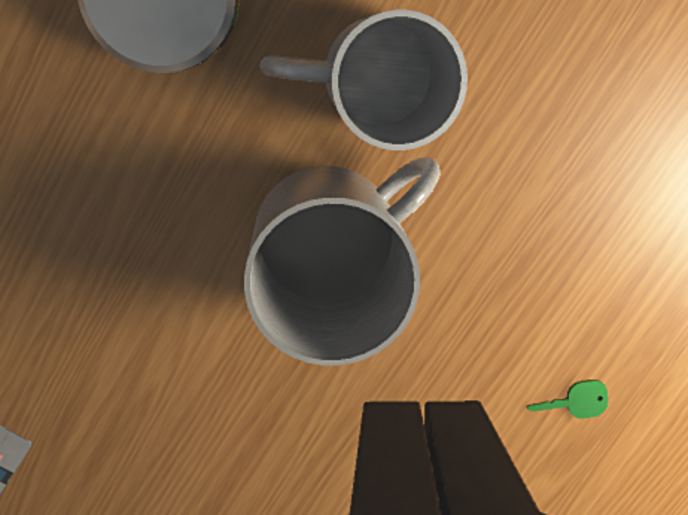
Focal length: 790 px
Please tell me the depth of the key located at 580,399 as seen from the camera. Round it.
54 cm
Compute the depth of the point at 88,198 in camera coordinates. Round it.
49 cm
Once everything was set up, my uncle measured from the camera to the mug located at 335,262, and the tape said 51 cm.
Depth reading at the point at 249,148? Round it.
49 cm
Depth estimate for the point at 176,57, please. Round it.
44 cm
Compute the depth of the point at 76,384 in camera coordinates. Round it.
53 cm
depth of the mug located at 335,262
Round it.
51 cm
